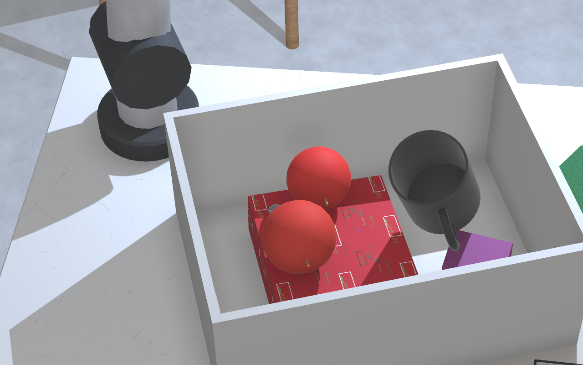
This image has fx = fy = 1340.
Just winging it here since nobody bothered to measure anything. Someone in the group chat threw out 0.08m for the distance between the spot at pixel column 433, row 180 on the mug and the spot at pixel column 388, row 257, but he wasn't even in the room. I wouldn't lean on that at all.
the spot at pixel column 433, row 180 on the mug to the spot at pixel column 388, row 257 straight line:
0.1m
